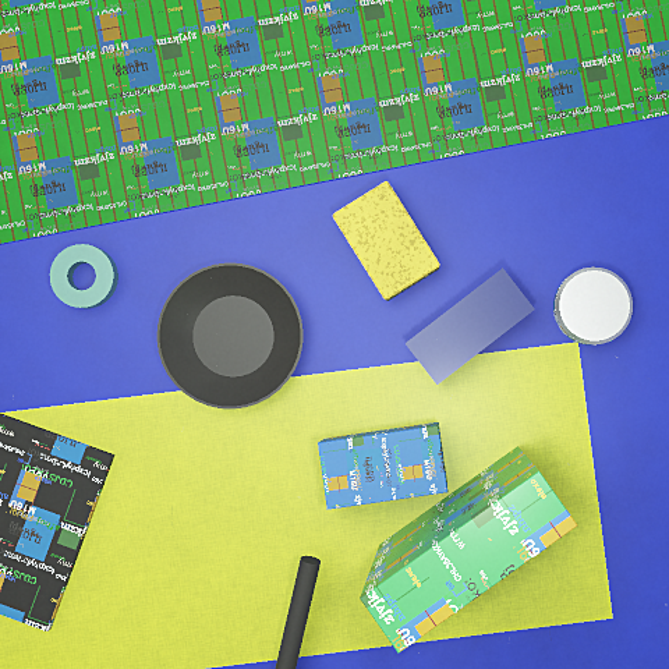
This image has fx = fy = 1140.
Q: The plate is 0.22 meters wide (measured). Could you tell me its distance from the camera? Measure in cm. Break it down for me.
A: True span: about 22.0 cm (from the question)
Edge pixels: (157, 328), (301, 343)
Span in the image = sqrt((301 - 157)^2 + (343 - 328)^2) = 145 px
Distance = focal length * true span / span in the image = 1140 * 22.0 / 145 = 173.0 cm
